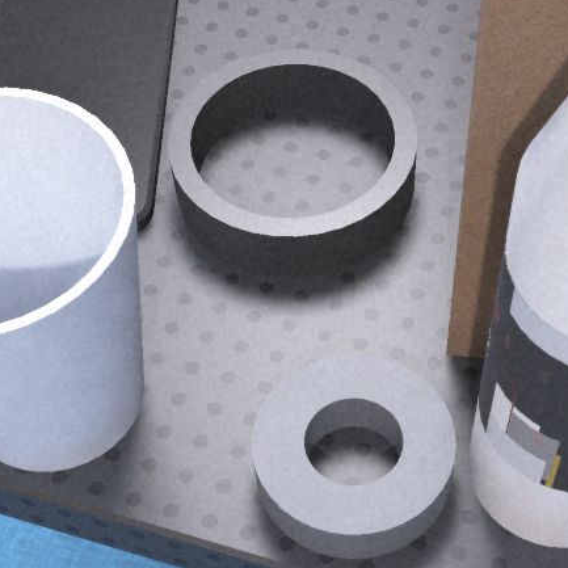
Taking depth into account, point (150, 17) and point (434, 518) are 25 centimeters apart.
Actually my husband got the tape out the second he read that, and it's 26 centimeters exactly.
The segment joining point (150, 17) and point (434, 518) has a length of 26 centimeters.
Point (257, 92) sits 49 centimeters from the camera.
